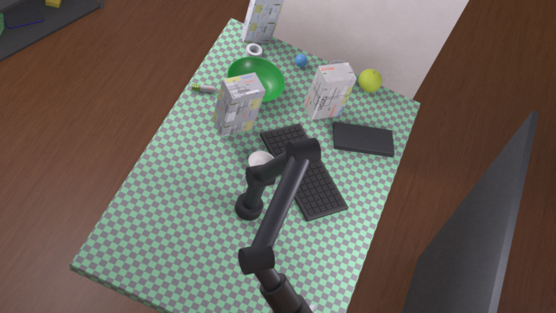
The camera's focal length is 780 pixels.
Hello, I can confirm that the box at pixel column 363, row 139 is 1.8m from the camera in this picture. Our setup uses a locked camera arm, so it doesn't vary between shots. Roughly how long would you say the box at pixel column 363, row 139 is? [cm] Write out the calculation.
Distance ≈ 180.0 cm (given)
Opposite edges: (333, 135), (393, 144)
Apparent span = √((393 - 333)² + (144 - 135)²) = 61 px
Physical span = distance · apparent span / focal length = 180.0 · 61 / 780 = 14.1 cm
